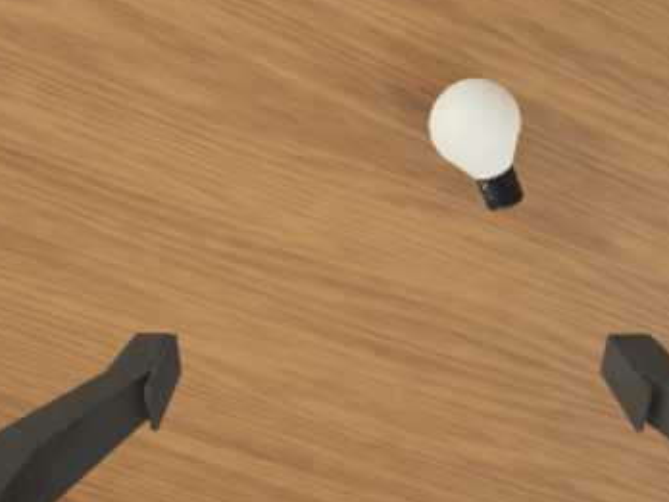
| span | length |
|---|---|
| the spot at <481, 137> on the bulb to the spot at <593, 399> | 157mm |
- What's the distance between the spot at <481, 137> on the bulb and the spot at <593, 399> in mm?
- 157 millimetres
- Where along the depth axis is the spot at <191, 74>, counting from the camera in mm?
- approx. 223 millimetres
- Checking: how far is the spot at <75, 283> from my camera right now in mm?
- approx. 264 millimetres
